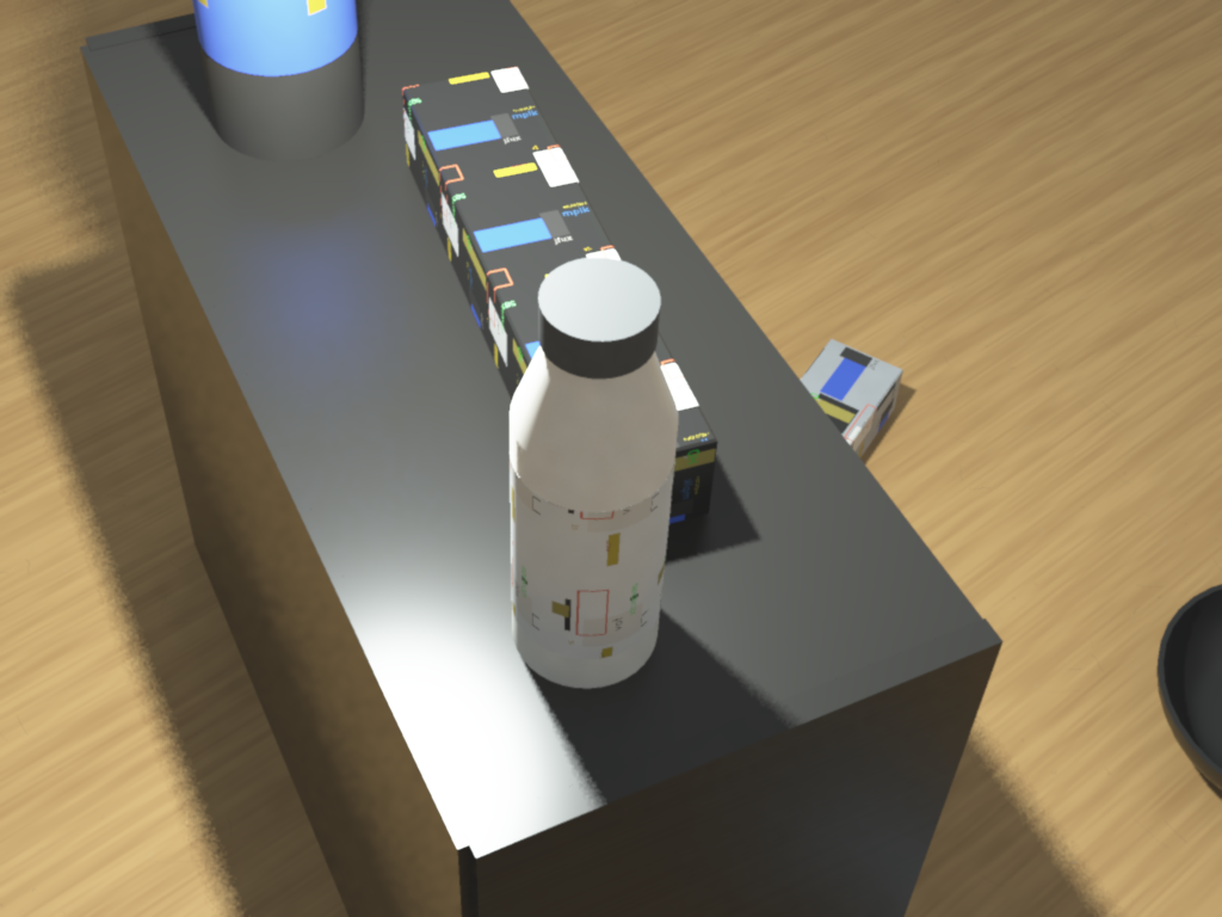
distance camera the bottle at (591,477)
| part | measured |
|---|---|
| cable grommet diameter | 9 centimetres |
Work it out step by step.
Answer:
True size ≈ 4.3 cm
Edge pixels: (510, 472), (673, 472)
Size in pixels = 673 - 510 = 163 px
Focal length ≈ 1700 px
Distance from the camera = focal length · true size / size in pixels = 1700 · 4.3 / 163 = 44.8 cm
